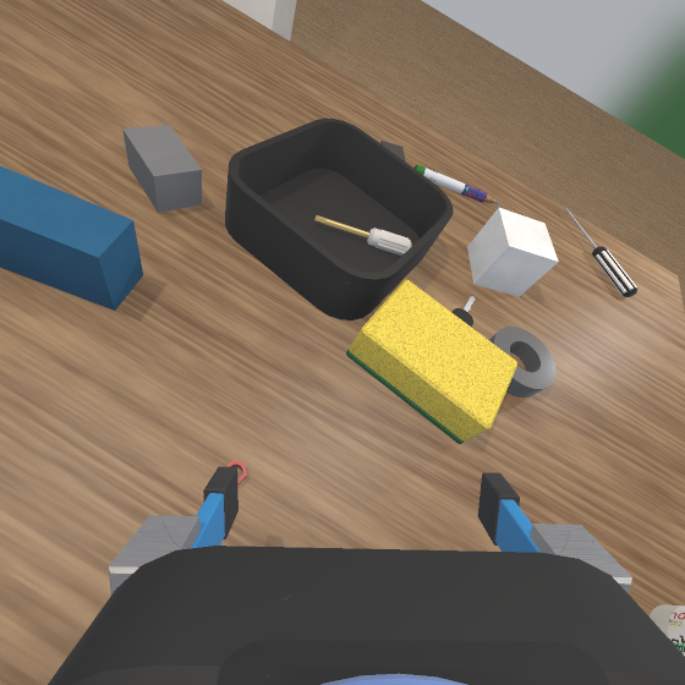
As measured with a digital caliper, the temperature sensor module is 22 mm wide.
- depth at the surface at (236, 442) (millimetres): 244
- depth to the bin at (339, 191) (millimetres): 407
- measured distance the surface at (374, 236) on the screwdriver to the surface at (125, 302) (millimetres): 221
